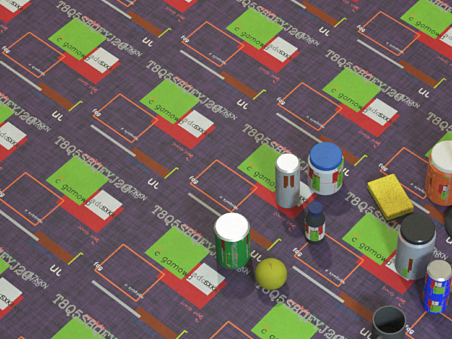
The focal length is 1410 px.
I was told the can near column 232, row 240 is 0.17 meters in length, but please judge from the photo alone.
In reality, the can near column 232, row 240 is 0.07 meters wide.
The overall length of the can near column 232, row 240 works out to 0.12 meters.
